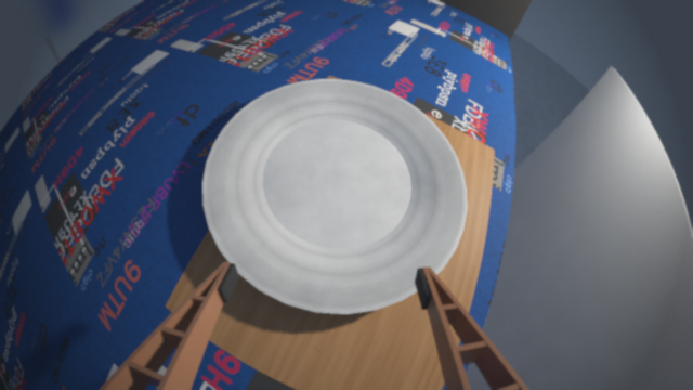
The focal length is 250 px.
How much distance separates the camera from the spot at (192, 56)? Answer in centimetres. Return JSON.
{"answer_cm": 29}
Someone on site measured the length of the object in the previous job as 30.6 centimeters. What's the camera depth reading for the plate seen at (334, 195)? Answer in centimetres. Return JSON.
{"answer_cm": 20.8}
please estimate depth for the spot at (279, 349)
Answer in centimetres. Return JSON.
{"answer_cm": 15.1}
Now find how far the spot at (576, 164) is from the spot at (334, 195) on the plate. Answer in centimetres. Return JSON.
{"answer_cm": 72.4}
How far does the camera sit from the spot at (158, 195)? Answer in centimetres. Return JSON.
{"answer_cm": 18.9}
